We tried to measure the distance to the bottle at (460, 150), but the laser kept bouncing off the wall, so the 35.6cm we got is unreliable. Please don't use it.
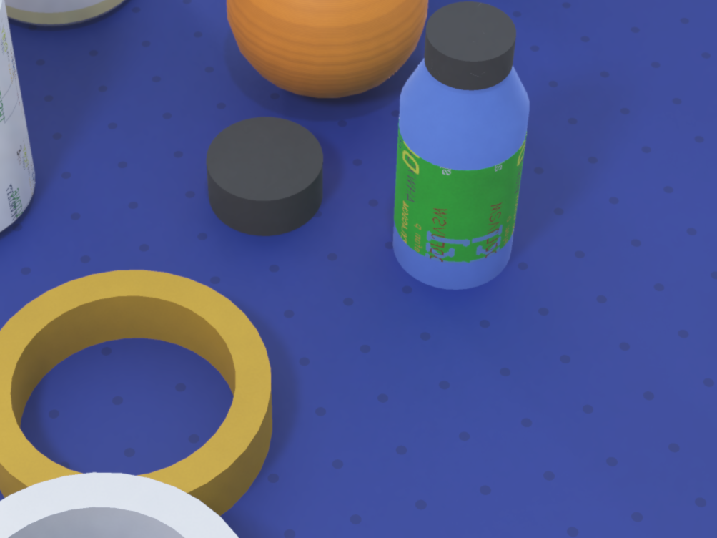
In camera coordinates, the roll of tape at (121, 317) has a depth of 61cm.
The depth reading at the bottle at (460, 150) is 57.8cm.
